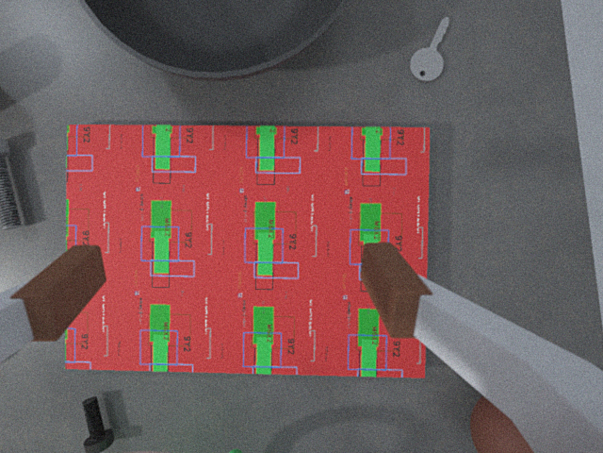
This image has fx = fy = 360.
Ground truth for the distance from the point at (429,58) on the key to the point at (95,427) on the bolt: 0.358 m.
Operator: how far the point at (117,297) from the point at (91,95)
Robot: 0.151 m
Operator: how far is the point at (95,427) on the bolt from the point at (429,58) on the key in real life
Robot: 0.358 m
